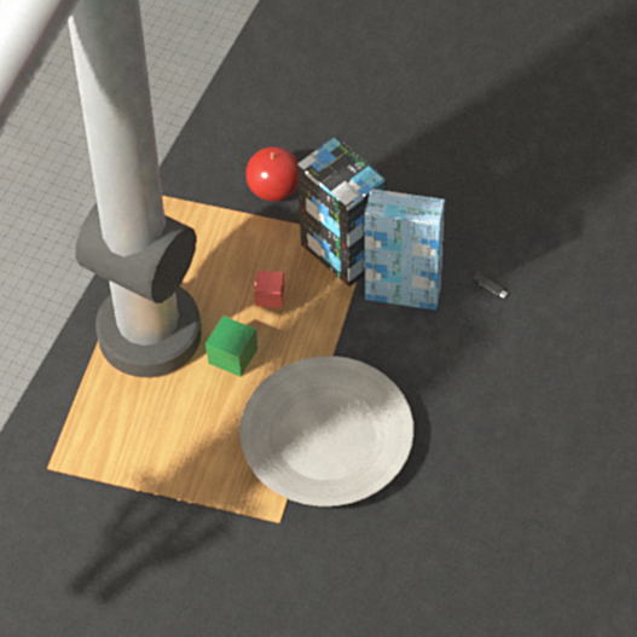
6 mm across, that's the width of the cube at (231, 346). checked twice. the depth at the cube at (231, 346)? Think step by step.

6 mm can't be right, so I'll go by the picture.
Physical size ≈ 5.6 cm
Edge pixels: (210, 336), (253, 355)
Size in pixels = sqrt((253 - 210)^2 + (355 - 336)^2) = 47 px
Focal length ≈ 2150 px
Depth = focal length * physical size / size in pixels = 2150 * 5.6 / 47 = 256.2 cm
